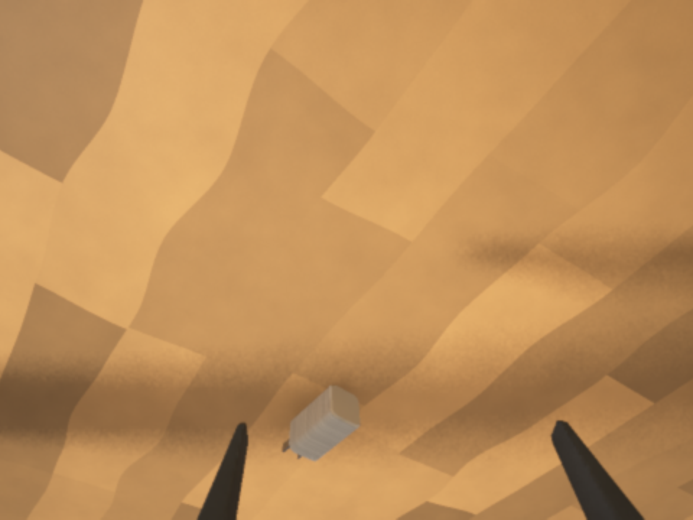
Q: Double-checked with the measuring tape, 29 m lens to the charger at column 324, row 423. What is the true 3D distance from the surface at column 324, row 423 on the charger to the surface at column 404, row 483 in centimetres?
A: 12.9 cm.
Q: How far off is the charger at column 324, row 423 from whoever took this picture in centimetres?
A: About 28.7 cm, going by the photo. Is 29 m a typo?
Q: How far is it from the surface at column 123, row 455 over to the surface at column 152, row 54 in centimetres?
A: 29.2 cm.
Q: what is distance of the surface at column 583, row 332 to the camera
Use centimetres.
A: 28.8 cm.
